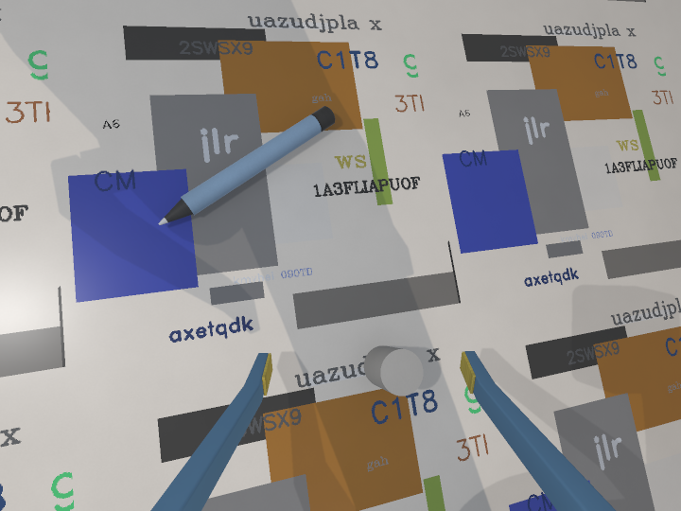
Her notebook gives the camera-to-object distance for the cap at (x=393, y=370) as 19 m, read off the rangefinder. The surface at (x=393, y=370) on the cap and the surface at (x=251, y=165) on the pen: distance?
Roughly 12.3 centimetres.

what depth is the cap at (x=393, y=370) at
Roughly 18.6 centimetres. The 19 m figure must have the wrong number or unit.

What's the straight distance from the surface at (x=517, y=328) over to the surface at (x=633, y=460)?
Around 10.6 centimetres, point to point.

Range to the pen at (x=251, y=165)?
Its depth is about 20.3 centimetres.

